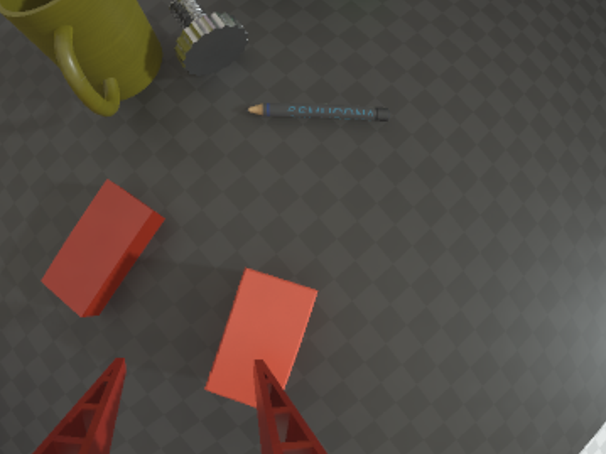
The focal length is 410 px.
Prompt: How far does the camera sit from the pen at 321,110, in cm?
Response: Roughly 25.8 cm.

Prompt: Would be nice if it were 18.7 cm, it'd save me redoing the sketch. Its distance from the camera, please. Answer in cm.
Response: Roughly 25.8 cm.

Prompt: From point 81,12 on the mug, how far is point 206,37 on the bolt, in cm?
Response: Roughly 7.9 cm.

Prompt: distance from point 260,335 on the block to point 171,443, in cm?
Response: Roughly 11.5 cm.

